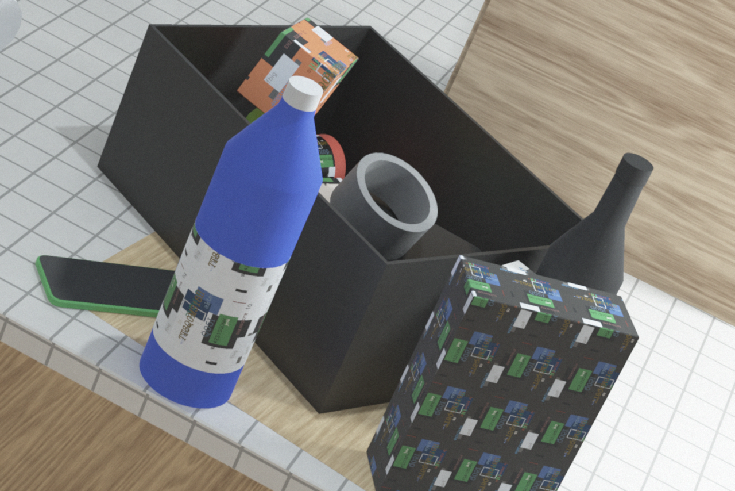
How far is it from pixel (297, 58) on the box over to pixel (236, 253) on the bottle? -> 0.32 meters
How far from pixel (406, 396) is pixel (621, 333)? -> 0.2 meters
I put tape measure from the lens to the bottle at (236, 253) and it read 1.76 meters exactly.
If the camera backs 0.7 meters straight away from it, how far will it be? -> 2.46 meters
